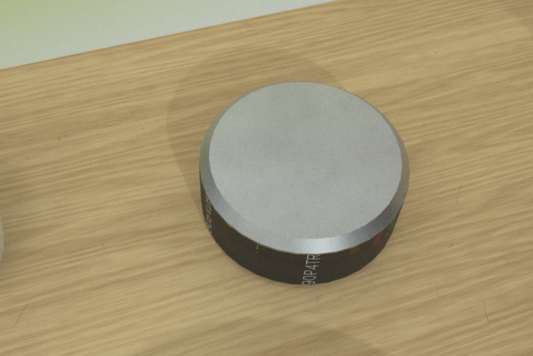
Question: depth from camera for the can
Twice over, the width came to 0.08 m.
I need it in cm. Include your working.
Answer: True span: about 8.0 cm (given)
Edge pixels: (200, 149), (398, 215)
Apparent span = sqrt((398 - 200)^2 + (215 - 149)^2) = 209 px
Focal length: about 720 px
Distance from the camera = focal length * true span / apparent span = 720 * 8.0 / 209 = 27.6 cm
